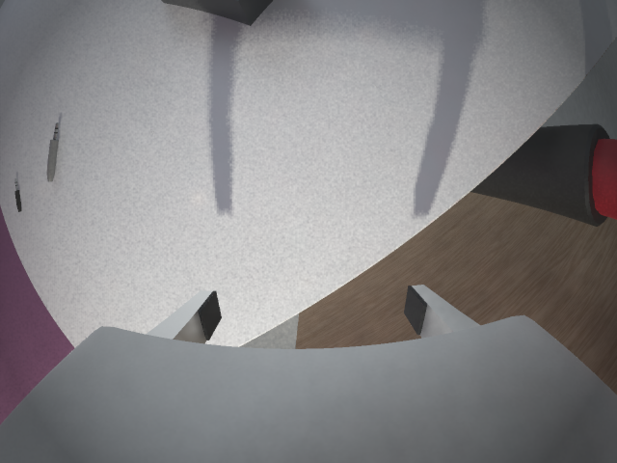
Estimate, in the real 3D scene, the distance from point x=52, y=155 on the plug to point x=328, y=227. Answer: around 223 mm
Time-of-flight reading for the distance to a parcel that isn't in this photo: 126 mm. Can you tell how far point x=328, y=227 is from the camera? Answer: around 122 mm
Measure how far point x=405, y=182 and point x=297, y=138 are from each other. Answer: around 59 mm
